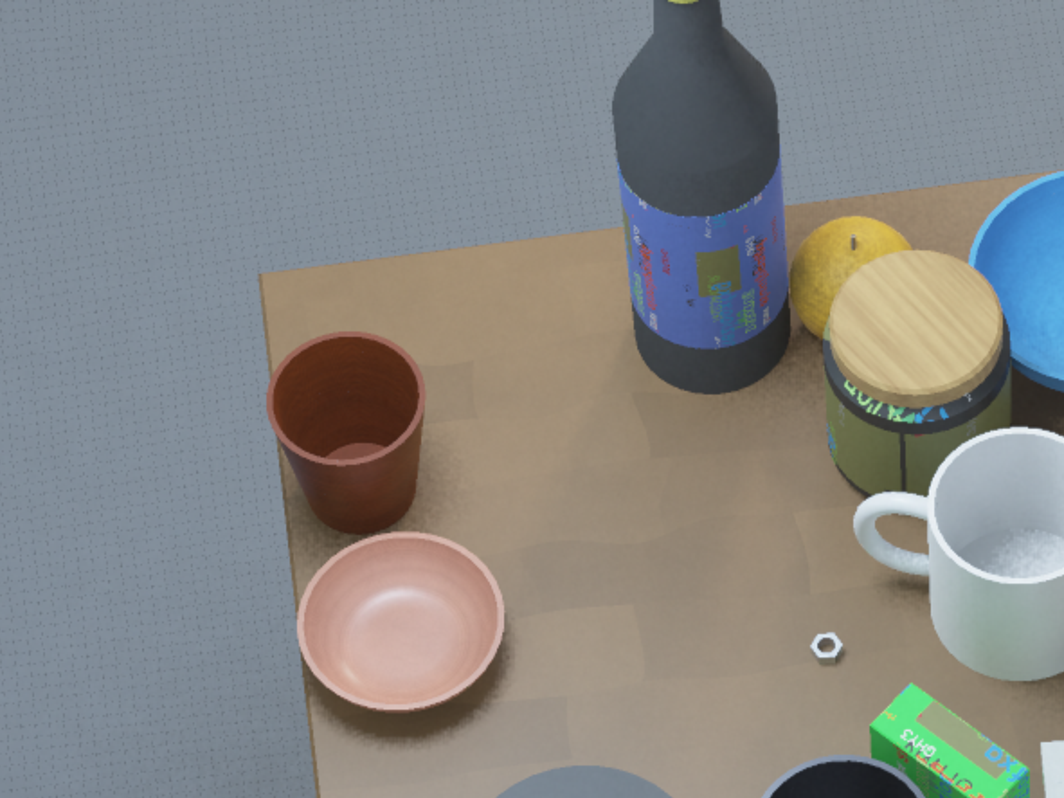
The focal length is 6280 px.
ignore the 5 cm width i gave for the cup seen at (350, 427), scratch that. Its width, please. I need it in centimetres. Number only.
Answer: 7
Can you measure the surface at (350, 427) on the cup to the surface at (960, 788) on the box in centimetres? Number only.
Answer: 38
